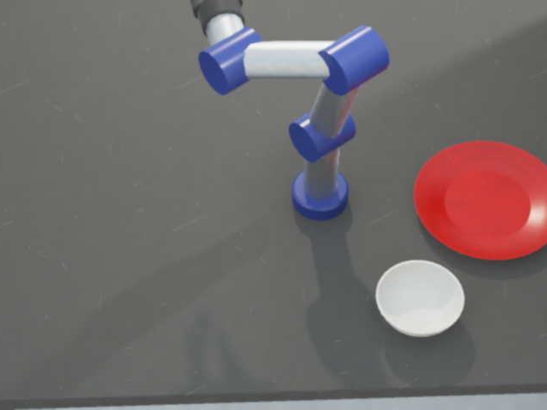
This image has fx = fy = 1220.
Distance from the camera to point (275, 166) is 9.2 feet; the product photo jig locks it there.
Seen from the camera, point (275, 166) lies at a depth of 9.2 feet.
